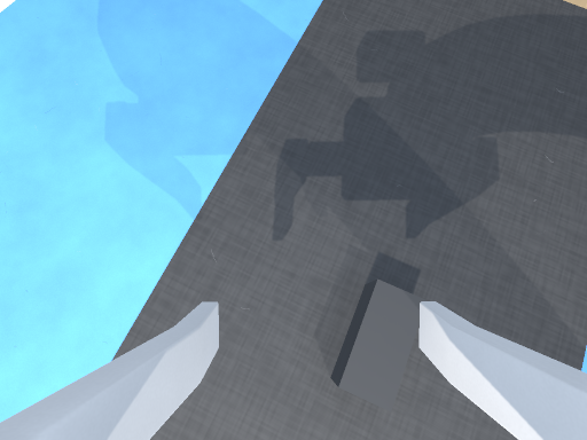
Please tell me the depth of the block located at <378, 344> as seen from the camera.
Approximately 205 millimetres.
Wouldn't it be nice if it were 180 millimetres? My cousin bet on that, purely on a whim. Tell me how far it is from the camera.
Approximately 205 millimetres.
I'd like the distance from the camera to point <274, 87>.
Approximately 294 millimetres.
